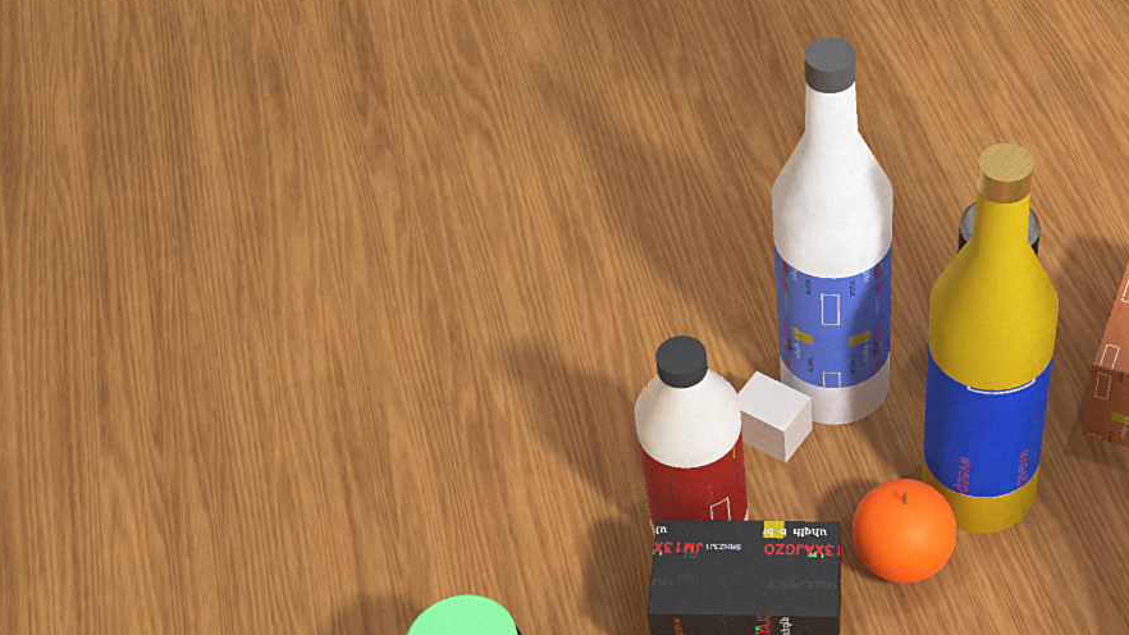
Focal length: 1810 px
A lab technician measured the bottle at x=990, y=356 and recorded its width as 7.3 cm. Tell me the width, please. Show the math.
Physical size ≈ 7.3 cm (your figure)
So the width is 7.3 cm.
